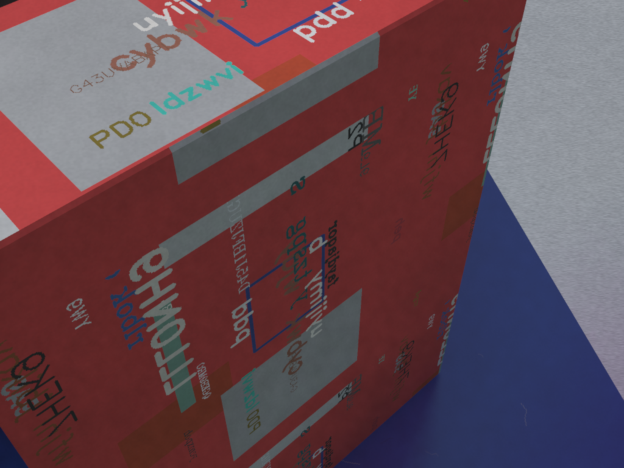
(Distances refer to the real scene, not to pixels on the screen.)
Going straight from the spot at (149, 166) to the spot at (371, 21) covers 0.059 meters.
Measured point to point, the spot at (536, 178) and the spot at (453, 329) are 1.475 meters apart.
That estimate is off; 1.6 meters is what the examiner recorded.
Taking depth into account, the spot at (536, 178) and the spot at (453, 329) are 1.6 meters apart.
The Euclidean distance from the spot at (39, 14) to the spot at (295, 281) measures 0.093 meters.
